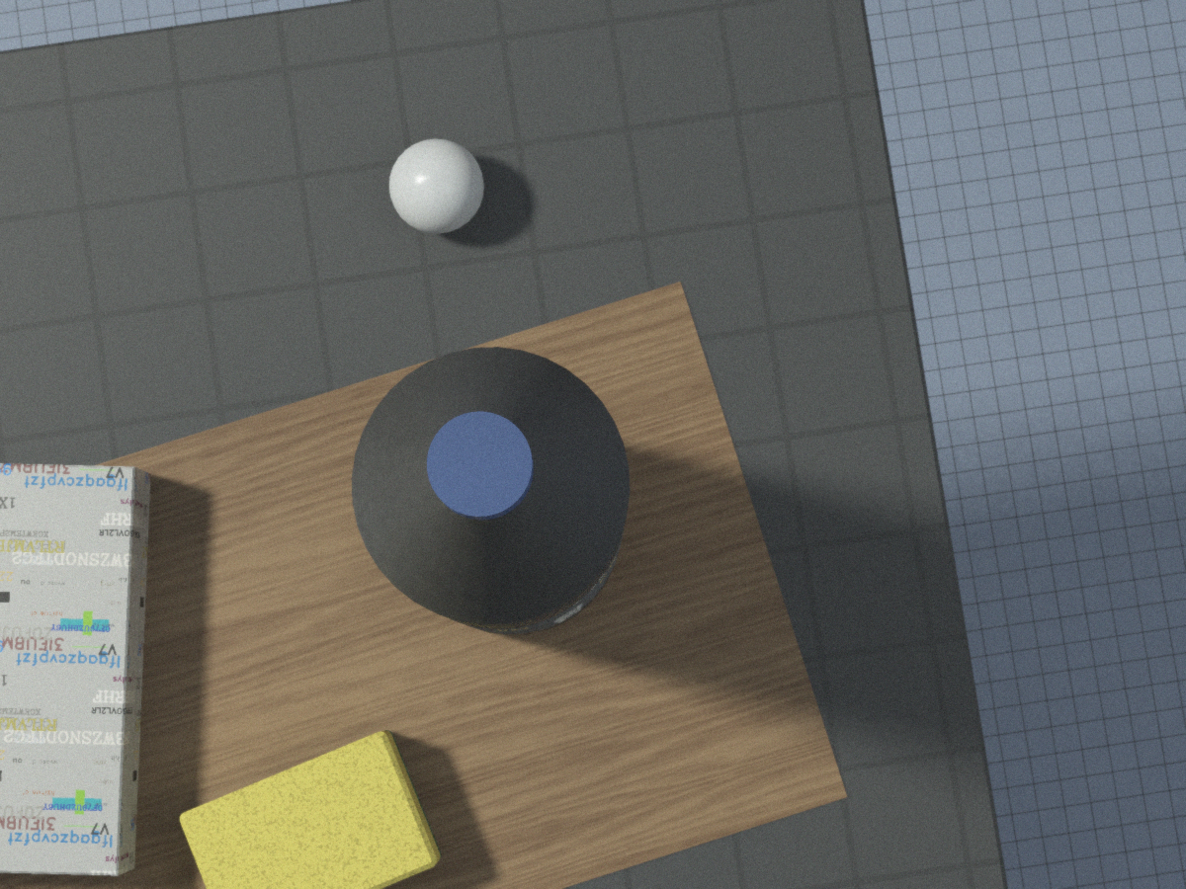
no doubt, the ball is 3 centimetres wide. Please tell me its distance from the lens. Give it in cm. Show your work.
Physical size = 3.0 cm (from the question)
Edge pixels: (389, 186), (483, 186)
Apparent size = 483 - 389 = 94 px
Focal length ~ 2470 px
Distance from the camera = focal length * physical size / apparent size = 2470 * 3.0 / 94 = 78.8 cm
